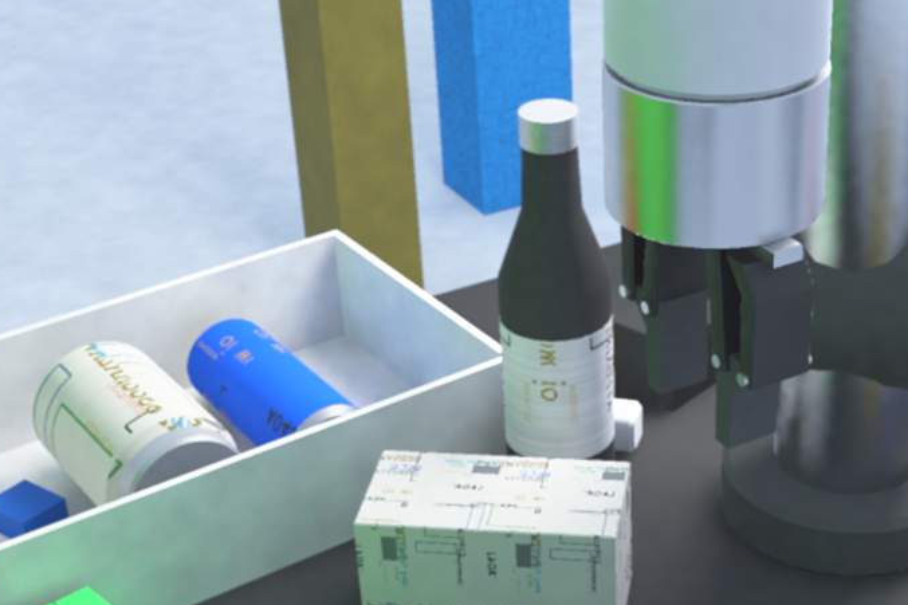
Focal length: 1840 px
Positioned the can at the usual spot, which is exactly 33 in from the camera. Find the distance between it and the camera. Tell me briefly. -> According to the information above, 33 in.
